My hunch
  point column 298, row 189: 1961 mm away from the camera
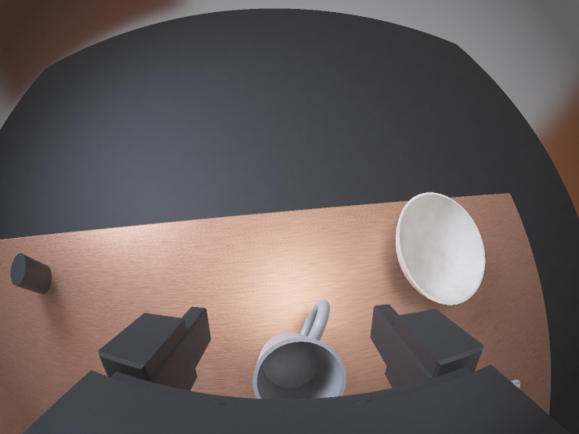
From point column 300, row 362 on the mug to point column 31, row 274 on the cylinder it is 376 mm.
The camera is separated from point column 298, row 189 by 1425 mm.
